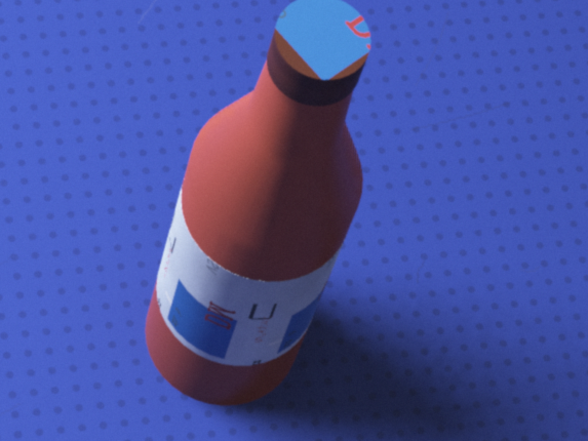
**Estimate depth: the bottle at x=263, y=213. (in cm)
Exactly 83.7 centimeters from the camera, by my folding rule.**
Based on your figure, 83.7 centimeters.

